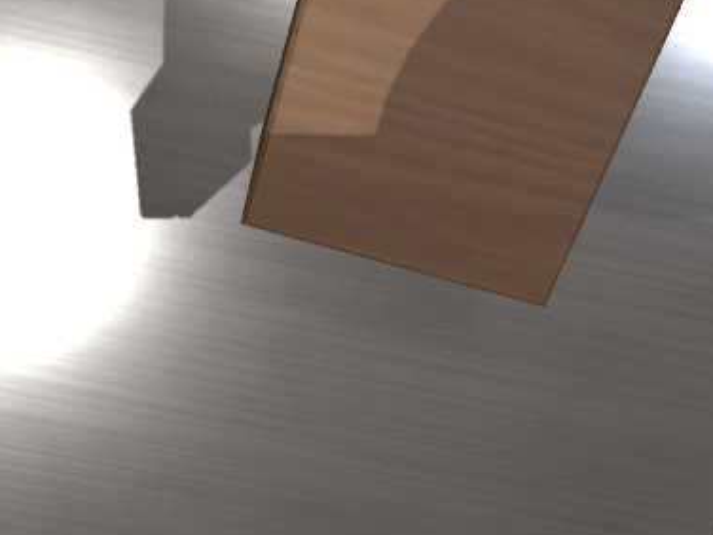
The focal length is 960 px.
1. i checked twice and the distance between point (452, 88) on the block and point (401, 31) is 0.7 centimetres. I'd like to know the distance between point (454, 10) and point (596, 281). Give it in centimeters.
~5.9 cm
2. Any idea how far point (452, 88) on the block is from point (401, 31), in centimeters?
0.7 cm
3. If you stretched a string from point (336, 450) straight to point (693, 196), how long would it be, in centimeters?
~6.2 cm
